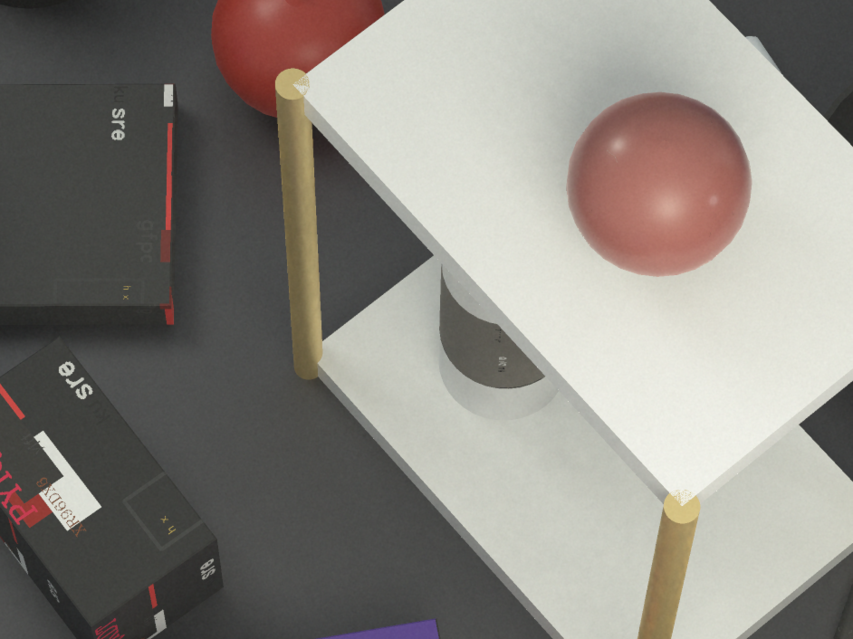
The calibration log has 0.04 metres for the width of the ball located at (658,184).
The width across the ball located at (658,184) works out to 0.04 metres.
